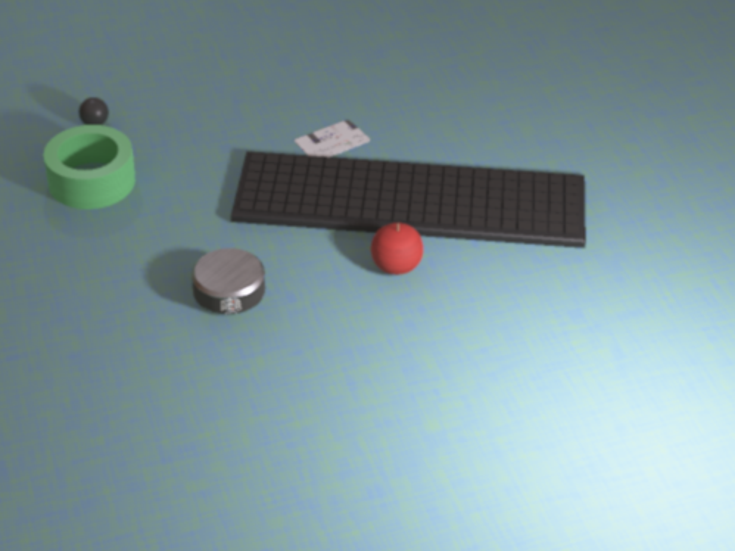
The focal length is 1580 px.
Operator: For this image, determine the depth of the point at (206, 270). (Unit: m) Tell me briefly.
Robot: Looks like 1.83 m.
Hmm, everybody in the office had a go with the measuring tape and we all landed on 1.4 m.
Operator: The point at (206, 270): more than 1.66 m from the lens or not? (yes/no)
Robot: No.
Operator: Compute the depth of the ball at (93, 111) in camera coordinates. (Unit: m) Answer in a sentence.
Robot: The camera is 1.57 m from the ball at (93, 111).
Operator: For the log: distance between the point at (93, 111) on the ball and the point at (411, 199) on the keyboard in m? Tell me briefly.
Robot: Straight line: 0.34 m.
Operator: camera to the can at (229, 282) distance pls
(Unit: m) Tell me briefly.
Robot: 1.39 m.
